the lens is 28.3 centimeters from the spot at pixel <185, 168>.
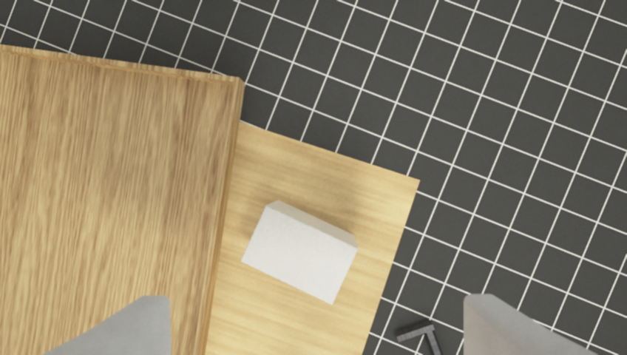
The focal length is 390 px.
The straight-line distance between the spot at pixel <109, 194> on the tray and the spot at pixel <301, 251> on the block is 15.6 centimeters.
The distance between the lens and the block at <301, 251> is 22.9 centimeters.
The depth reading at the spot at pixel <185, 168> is 28.3 centimeters.
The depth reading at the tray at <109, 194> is 28.6 centimeters.
